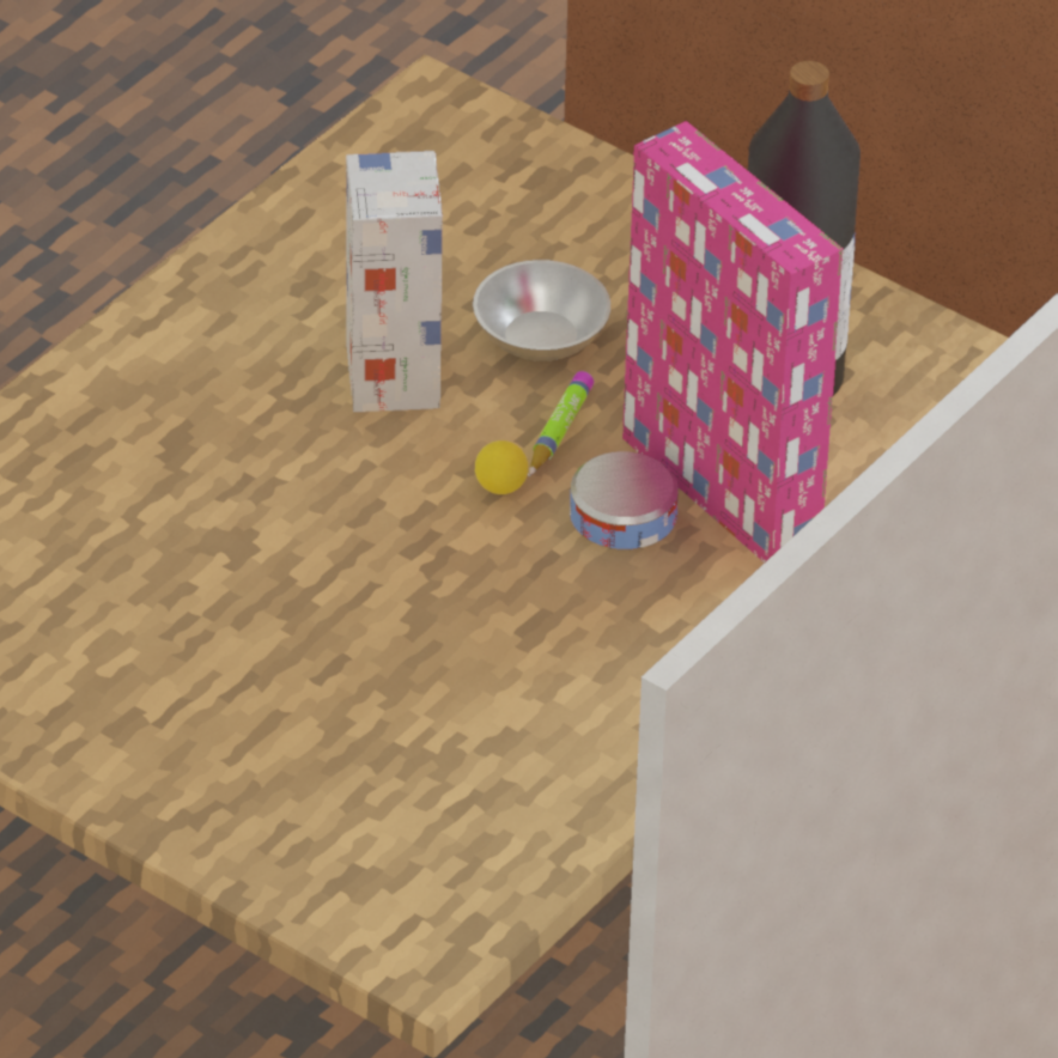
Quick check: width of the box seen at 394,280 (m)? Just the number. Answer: 0.07
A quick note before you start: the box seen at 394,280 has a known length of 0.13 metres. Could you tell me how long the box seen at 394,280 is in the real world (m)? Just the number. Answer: 0.13
